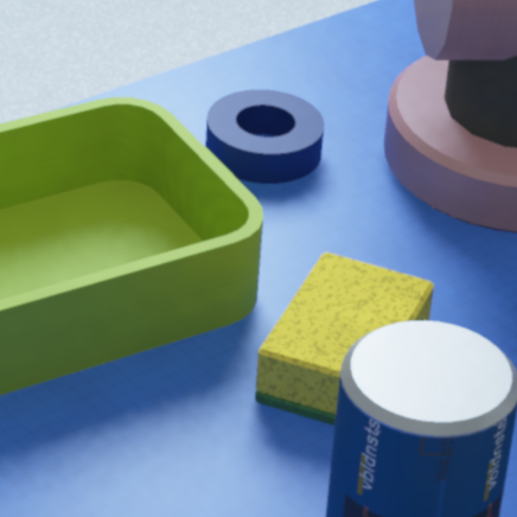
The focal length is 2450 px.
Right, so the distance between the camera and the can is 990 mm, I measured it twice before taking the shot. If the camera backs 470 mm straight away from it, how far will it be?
Going by the figure you gave, it's 1460 mm.

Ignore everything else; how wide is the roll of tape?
The roll of tape has a width of 61 mm.

